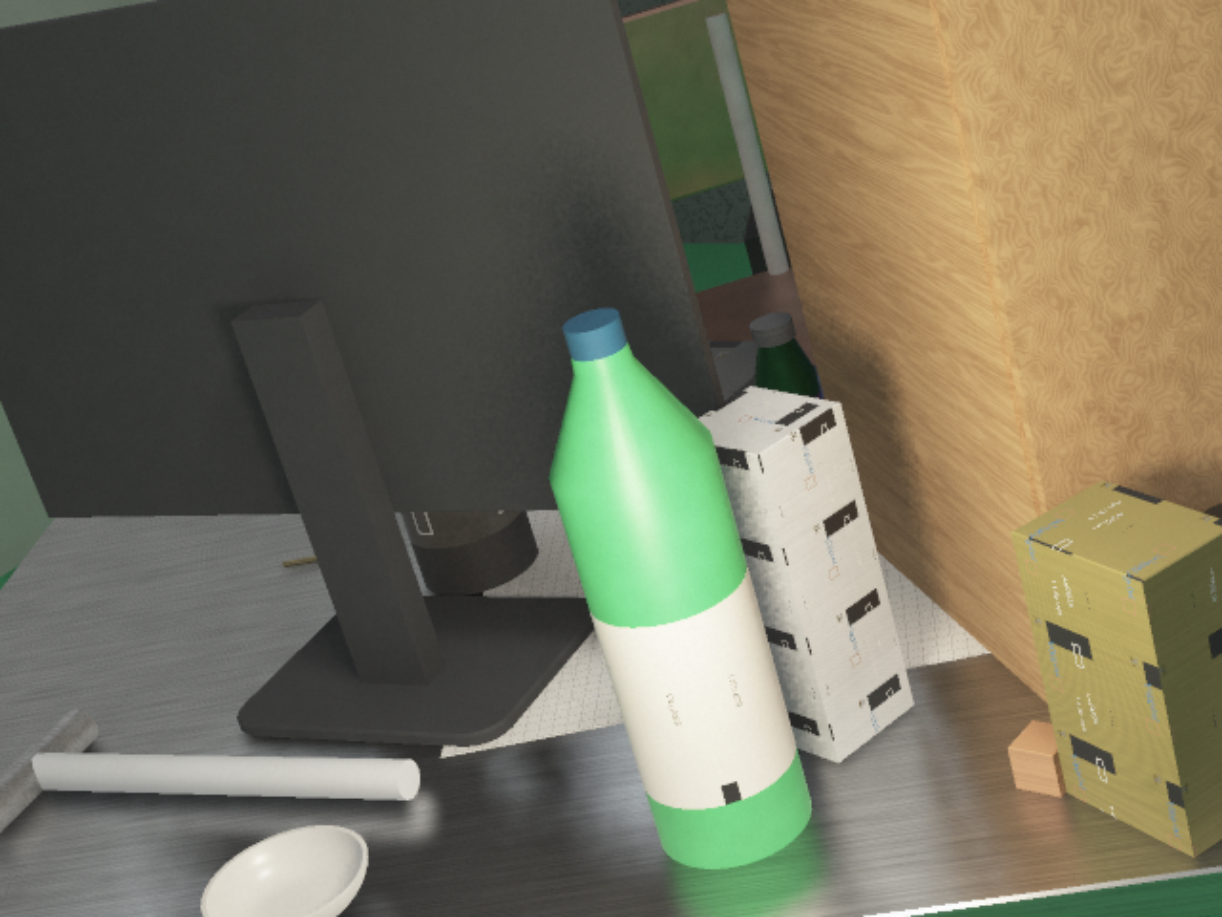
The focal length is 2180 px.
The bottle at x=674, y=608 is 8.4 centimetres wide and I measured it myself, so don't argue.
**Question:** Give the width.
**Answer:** 8.4 centimetres wide.

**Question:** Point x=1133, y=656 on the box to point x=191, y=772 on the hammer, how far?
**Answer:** I get 63.3 centimetres.

